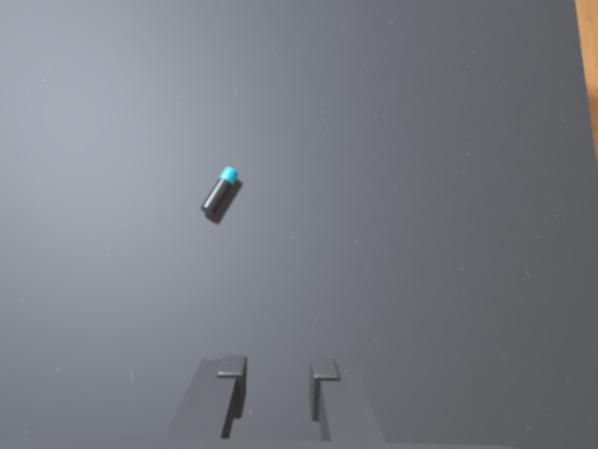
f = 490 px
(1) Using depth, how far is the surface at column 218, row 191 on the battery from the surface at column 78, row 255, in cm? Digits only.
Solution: 13.9
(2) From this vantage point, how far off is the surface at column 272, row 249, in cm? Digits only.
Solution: 44.8
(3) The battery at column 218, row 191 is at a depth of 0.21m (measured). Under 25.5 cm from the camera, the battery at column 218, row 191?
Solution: Yes
